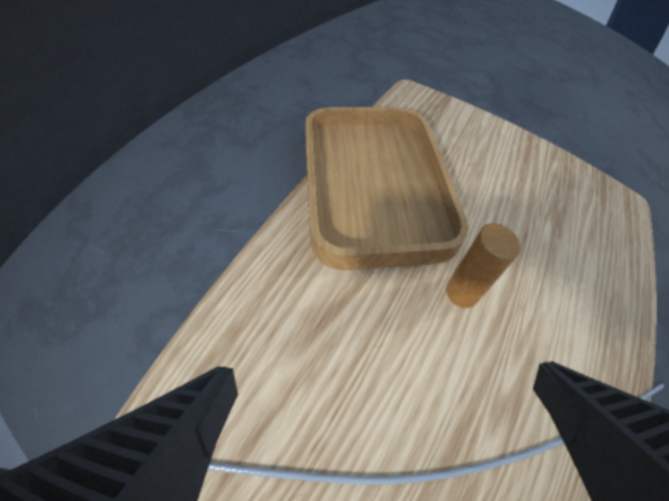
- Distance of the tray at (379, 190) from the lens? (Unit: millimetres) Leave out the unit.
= 299
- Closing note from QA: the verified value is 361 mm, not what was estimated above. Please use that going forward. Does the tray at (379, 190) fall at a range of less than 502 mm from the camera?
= yes
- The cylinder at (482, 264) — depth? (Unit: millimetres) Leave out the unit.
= 239
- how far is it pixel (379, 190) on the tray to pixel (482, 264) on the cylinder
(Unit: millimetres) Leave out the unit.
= 154
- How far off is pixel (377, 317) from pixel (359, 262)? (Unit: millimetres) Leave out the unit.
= 49
